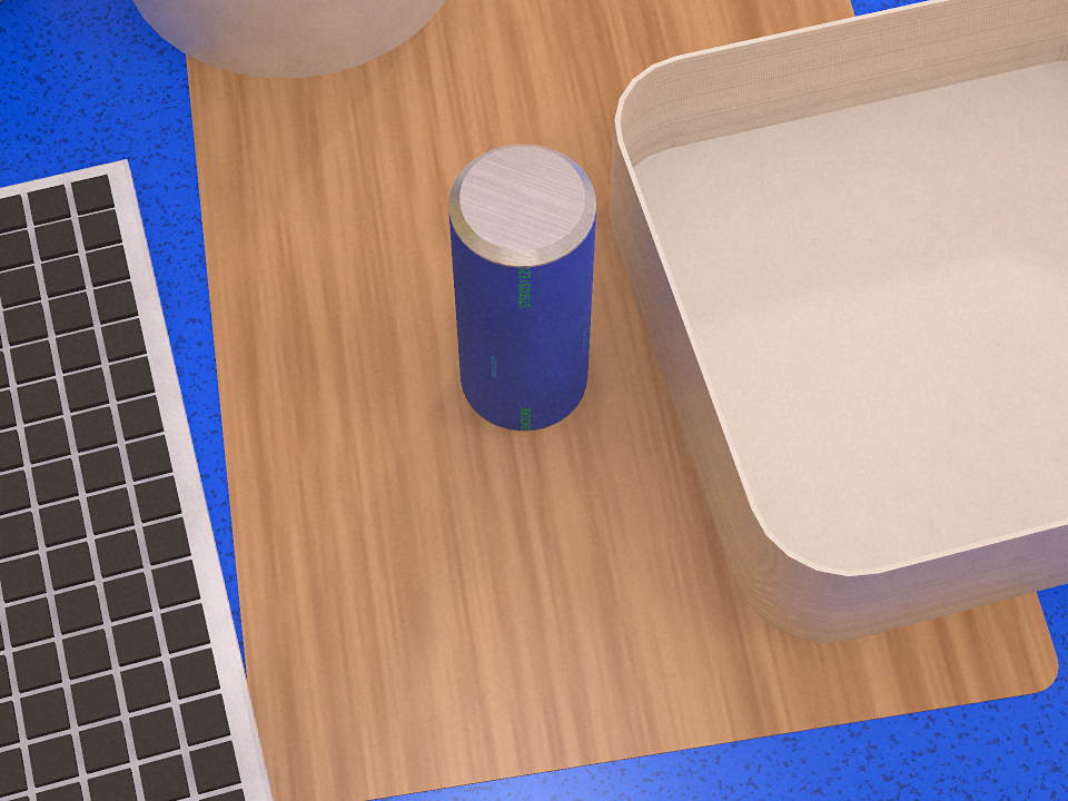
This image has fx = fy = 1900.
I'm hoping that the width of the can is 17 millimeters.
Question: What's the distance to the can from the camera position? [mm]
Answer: 679 millimeters, roughly.

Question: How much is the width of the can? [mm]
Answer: Approximately 51 millimeters.

